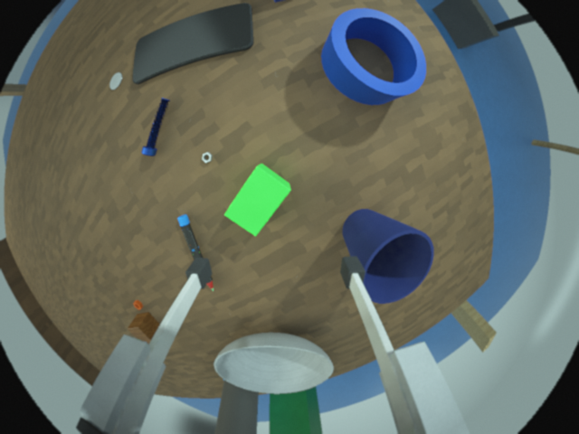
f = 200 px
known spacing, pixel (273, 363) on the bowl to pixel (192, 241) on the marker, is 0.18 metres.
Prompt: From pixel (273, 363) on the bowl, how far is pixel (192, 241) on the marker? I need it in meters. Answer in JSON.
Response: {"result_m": 0.18}

